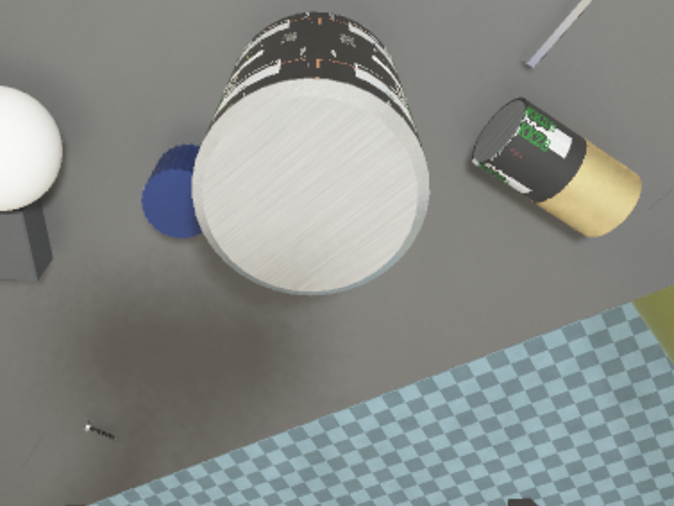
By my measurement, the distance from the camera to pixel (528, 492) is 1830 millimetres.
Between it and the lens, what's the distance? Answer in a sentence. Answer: Measured from the camera, pixel (528, 492) is 1830 millimetres away.
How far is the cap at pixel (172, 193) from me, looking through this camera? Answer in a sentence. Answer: Seen from the camera, the cap at pixel (172, 193) lies at a depth of 423 millimetres.
